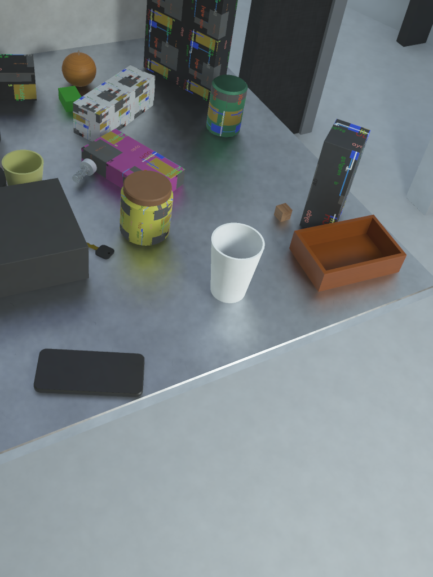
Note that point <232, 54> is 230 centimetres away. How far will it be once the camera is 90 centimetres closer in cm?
140
